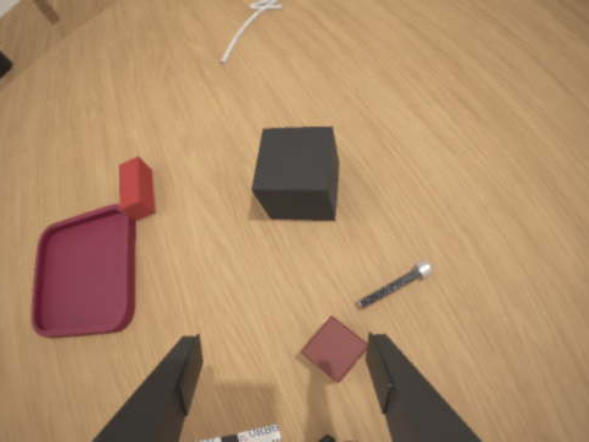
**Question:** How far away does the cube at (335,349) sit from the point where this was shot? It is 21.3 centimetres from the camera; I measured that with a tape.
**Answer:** 21.3 centimetres

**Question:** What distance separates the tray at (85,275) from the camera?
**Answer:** 30.6 centimetres

